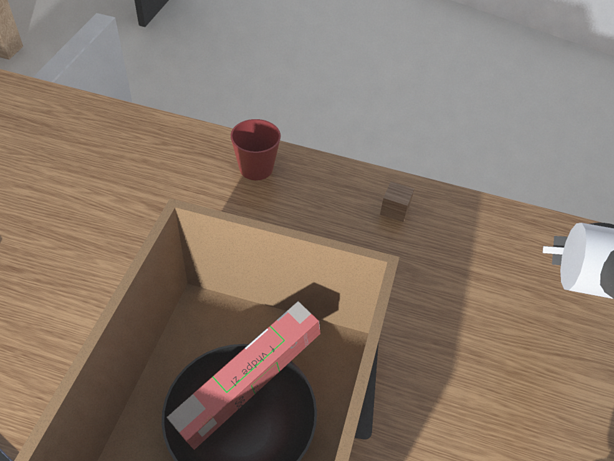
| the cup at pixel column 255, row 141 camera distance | 109.5 centimeters |
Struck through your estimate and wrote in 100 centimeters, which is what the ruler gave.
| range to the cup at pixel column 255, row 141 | 100 centimeters |
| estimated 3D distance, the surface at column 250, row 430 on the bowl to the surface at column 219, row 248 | 21.5 centimeters |
